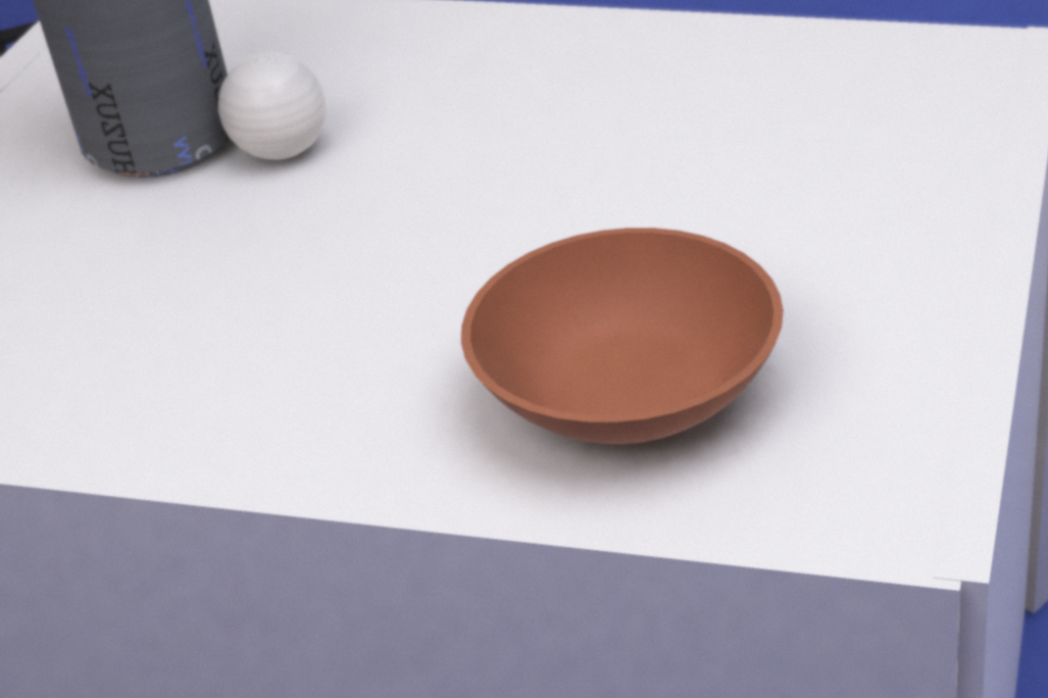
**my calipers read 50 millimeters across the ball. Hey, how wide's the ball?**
50 millimeters

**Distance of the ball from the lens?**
862 millimeters

